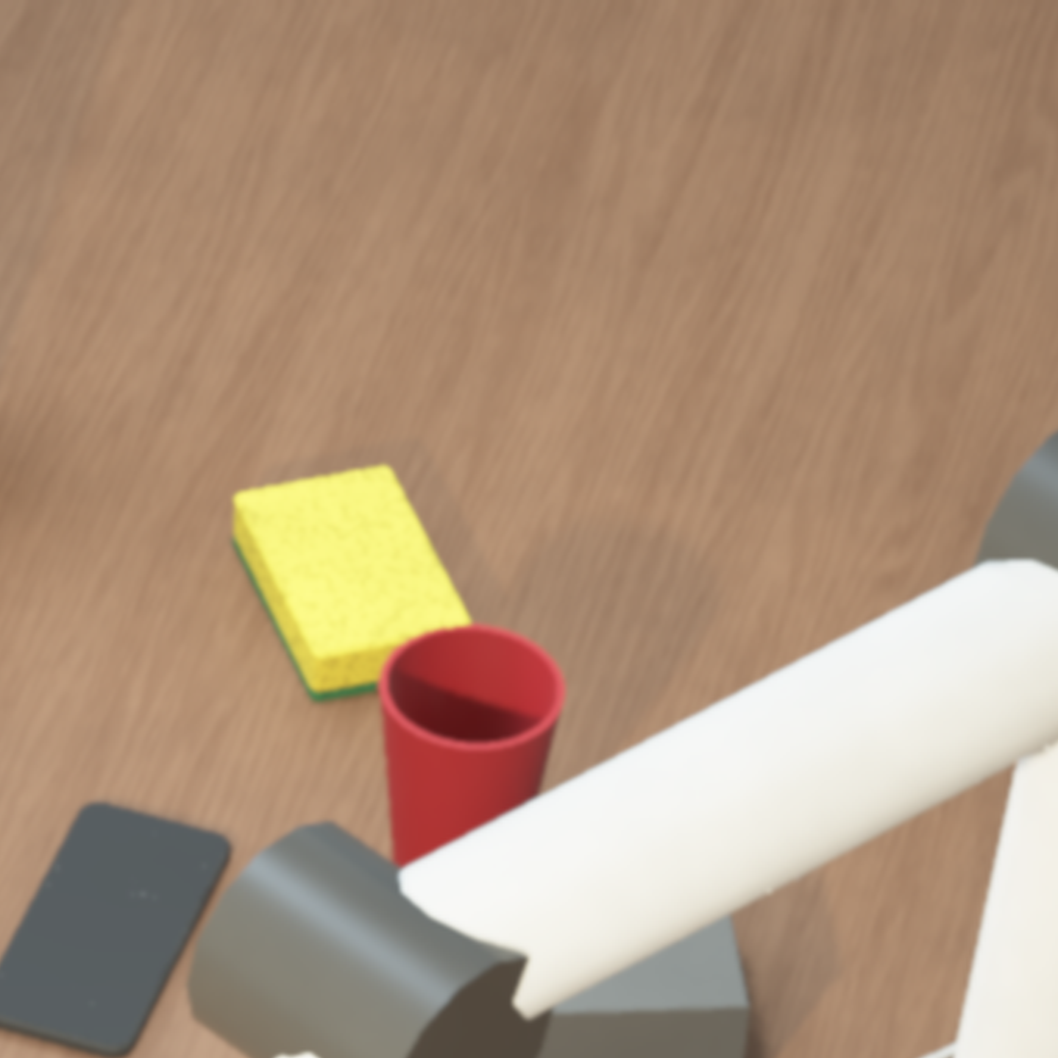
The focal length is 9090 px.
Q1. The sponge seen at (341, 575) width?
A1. 8 cm

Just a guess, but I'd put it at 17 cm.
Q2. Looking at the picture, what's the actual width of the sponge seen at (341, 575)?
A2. 8 cm

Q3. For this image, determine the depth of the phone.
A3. 390 cm

